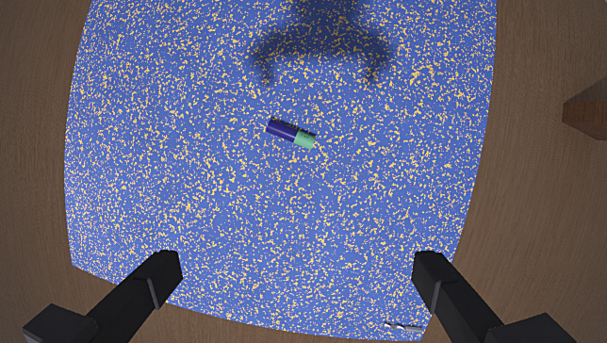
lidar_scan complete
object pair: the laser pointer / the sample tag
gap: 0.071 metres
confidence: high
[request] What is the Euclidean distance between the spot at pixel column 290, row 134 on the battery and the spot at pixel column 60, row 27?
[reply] ~1.959 metres
